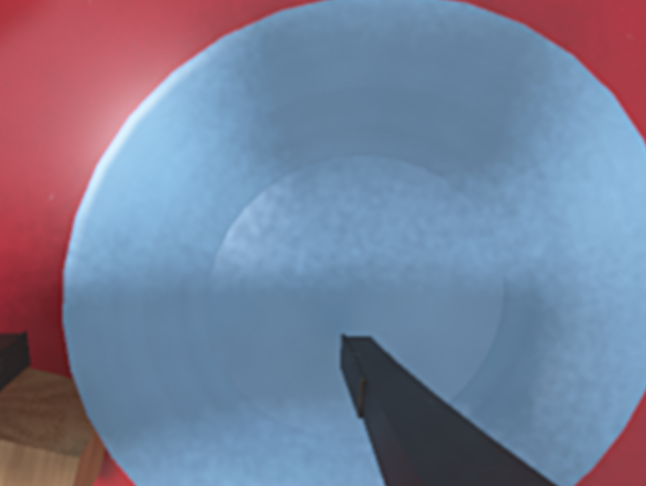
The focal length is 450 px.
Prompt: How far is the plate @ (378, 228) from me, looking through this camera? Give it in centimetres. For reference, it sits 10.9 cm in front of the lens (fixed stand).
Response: 10.9 cm

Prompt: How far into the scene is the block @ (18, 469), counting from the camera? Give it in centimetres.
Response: 8.3 cm

